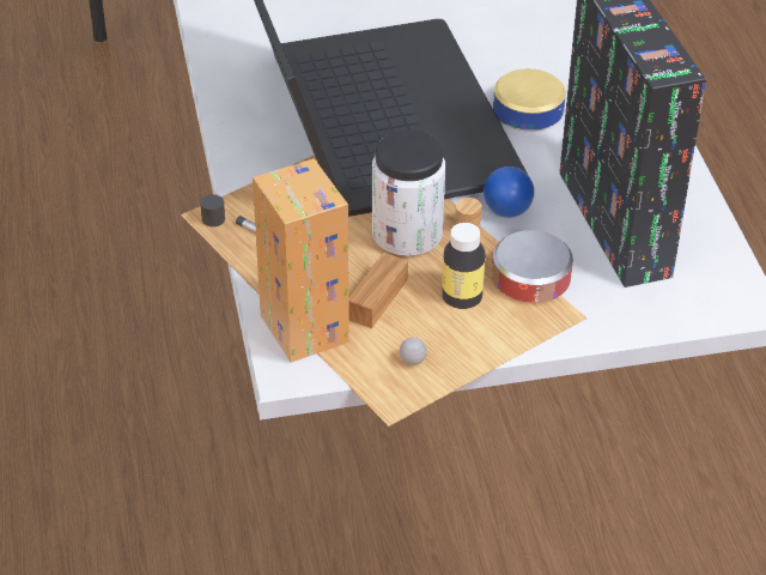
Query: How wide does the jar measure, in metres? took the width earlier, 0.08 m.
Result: 0.08 m.
